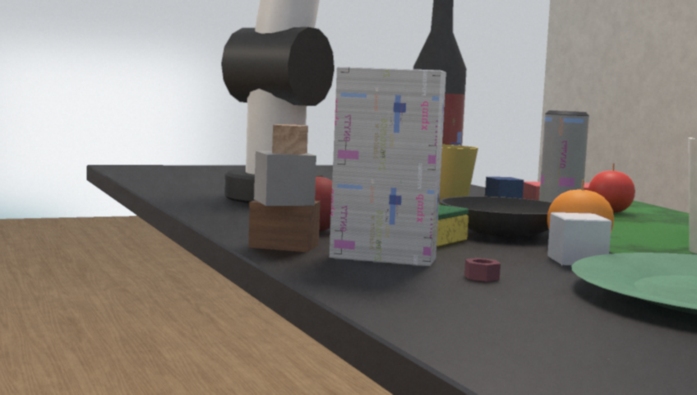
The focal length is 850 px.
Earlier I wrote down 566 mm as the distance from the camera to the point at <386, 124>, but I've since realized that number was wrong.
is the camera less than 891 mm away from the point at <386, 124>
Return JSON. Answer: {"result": true}
